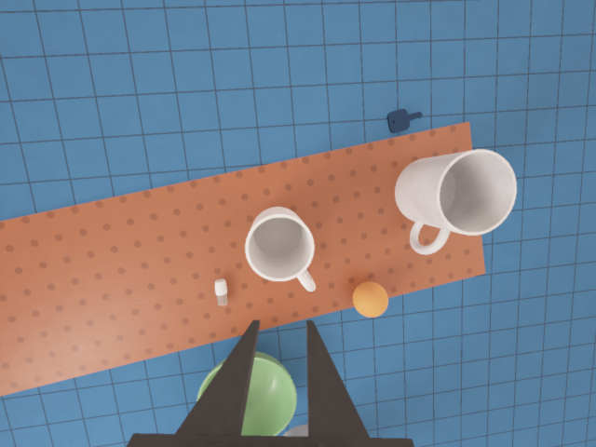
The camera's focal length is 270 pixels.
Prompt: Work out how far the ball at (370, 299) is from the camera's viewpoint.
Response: In camera coordinates, the ball at (370, 299) has a depth of 338 mm.

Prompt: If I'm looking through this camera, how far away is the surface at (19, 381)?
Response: Relative to the camera, the surface at (19, 381) sits at a depth of 352 mm.

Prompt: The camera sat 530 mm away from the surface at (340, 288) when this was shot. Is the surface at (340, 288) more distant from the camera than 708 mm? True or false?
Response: False.

